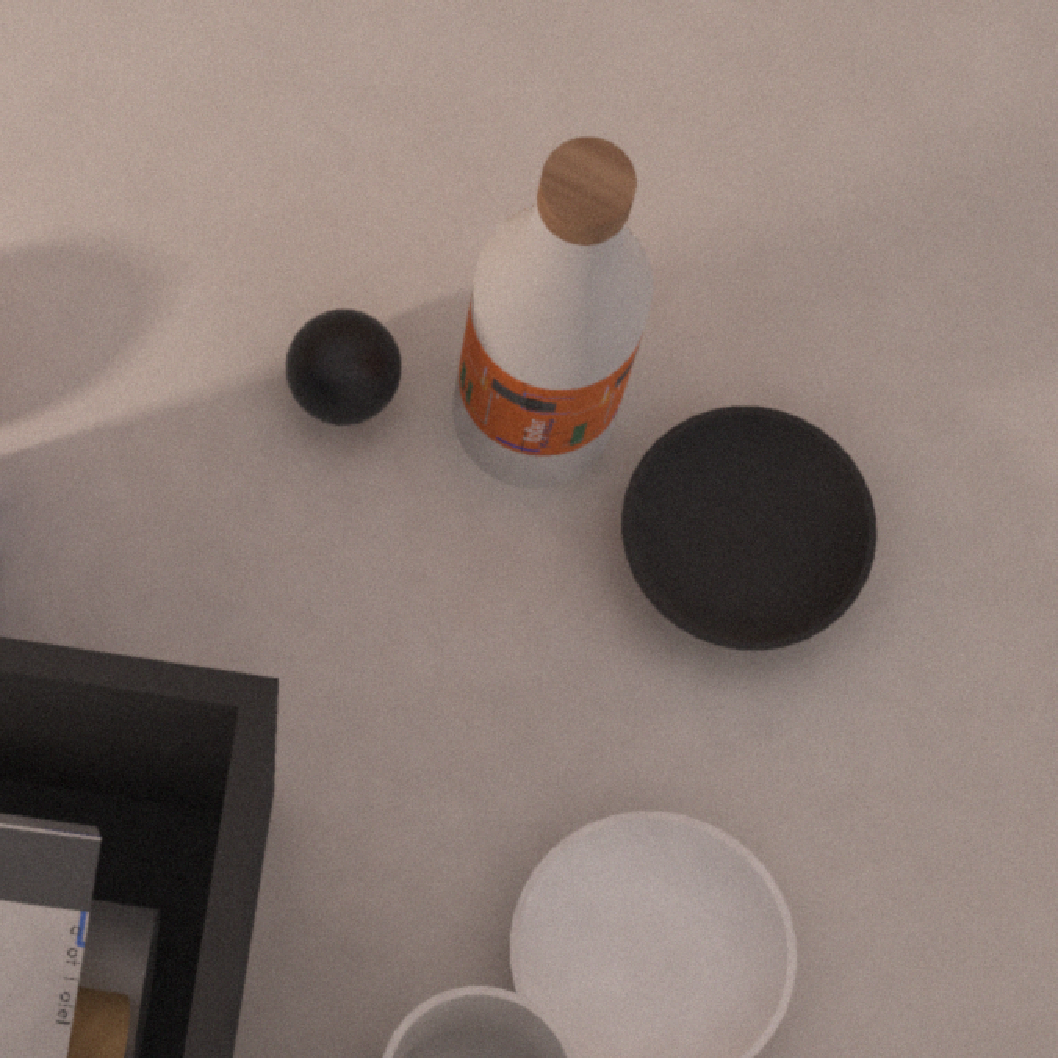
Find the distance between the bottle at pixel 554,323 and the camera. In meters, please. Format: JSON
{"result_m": 1.23}

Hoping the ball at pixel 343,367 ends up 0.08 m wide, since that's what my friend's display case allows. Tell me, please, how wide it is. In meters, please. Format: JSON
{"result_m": 0.04}

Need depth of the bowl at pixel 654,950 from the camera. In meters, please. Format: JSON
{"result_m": 1.33}

